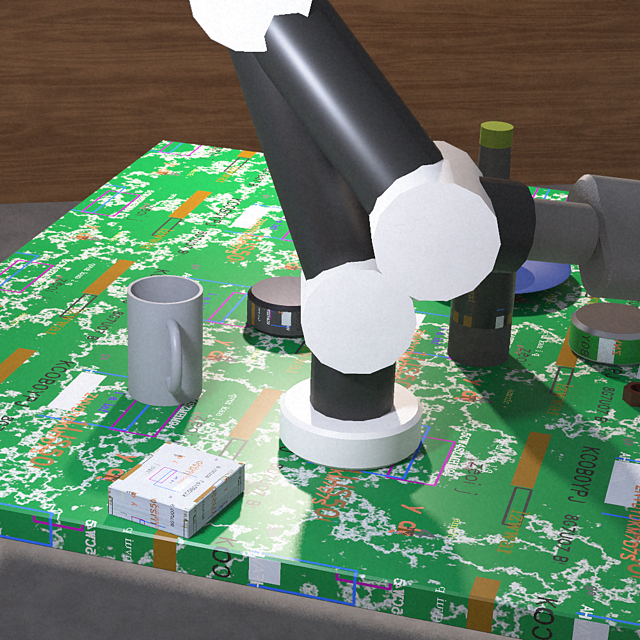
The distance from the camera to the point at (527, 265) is 1.77 m.
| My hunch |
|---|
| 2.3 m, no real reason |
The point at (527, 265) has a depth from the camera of 1.77 m.
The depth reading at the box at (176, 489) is 1.25 m.
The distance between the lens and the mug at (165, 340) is 1.41 m.
